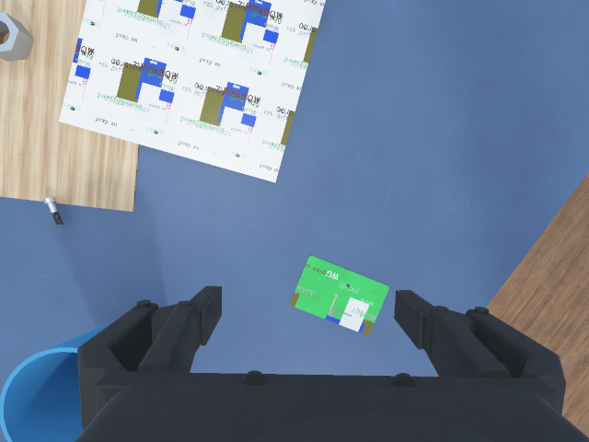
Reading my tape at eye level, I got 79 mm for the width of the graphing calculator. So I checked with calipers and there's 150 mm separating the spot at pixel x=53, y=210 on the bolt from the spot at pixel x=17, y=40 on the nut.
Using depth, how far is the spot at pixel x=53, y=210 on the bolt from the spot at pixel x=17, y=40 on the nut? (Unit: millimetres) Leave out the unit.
150
